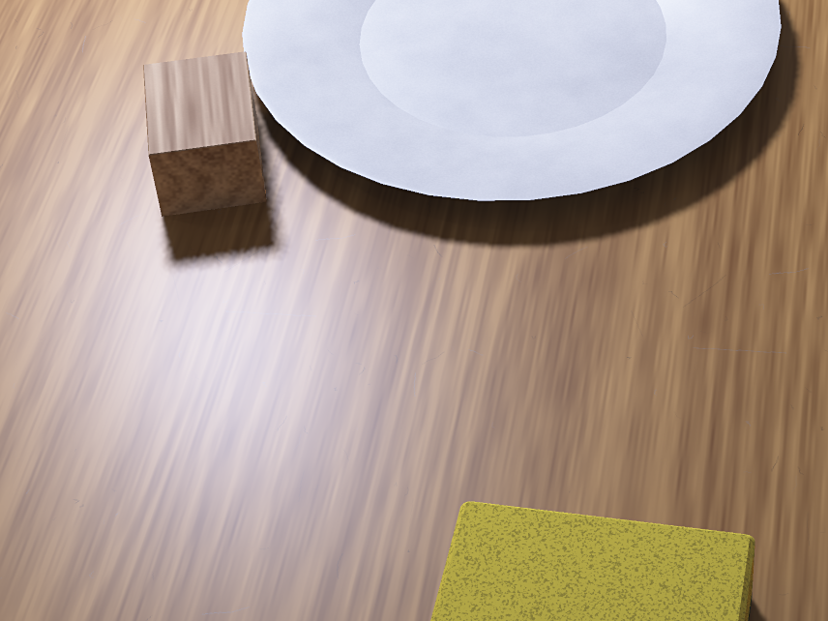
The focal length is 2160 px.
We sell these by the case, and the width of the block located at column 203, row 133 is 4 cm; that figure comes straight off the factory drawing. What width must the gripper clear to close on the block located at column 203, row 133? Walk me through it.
Physical size = 4.0 cm (given)
There's nothing to calculate: the width is 4.0 cm.
